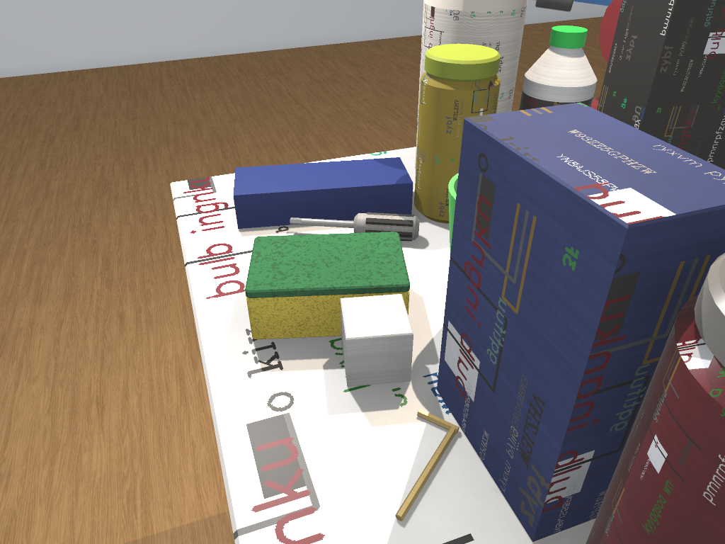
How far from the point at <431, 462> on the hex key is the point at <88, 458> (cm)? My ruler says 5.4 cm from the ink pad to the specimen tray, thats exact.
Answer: 98.7 cm
